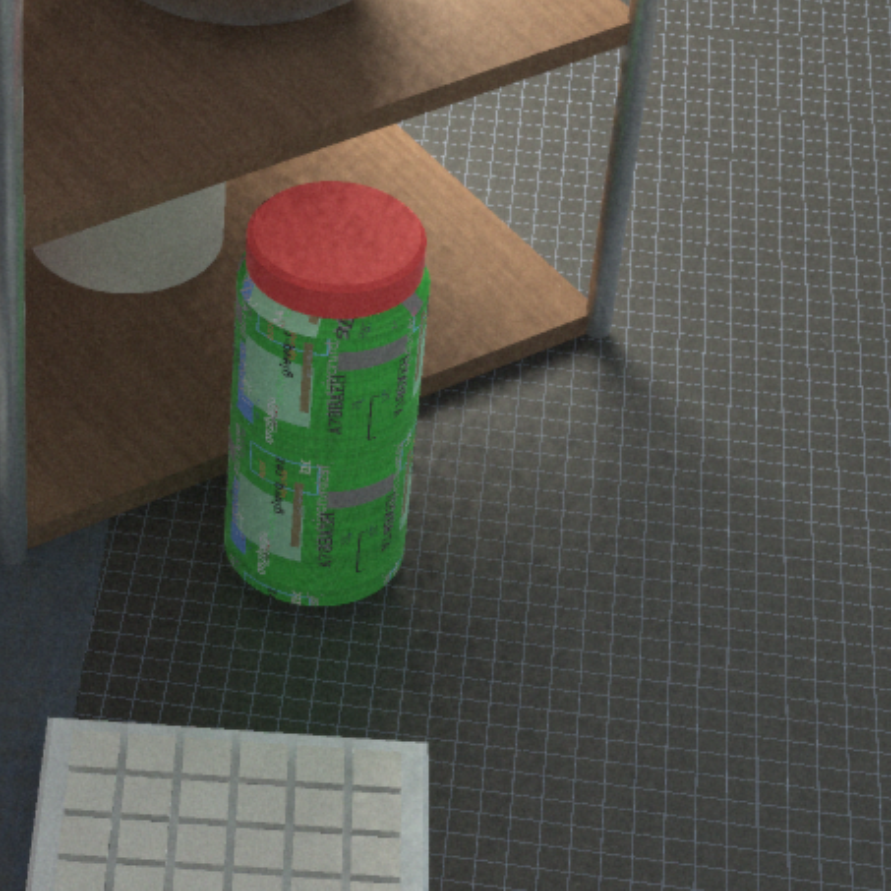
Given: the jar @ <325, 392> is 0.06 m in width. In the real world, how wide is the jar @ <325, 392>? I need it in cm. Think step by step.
Actual size = 6.0 cm (as stated)
No estimate is needed, so the answer is 6.0 cm.
